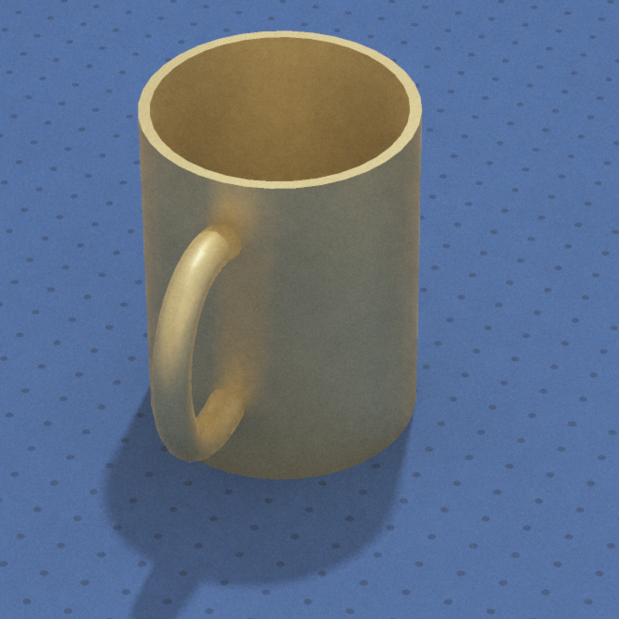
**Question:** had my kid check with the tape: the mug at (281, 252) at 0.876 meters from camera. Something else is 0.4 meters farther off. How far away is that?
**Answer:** 1.276 meters

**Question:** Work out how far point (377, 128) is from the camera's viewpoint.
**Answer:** 0.927 meters

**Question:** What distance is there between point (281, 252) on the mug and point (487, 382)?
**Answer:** 0.111 meters

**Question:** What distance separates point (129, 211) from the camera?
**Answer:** 1.032 meters

